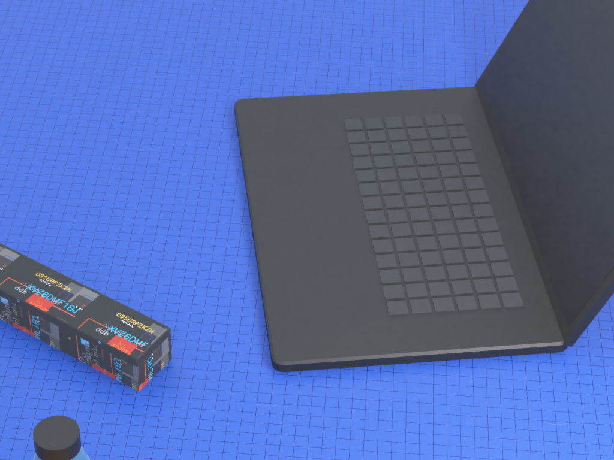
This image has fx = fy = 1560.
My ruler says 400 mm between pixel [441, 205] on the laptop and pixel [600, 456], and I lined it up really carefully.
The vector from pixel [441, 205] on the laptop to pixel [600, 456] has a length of 400 mm.
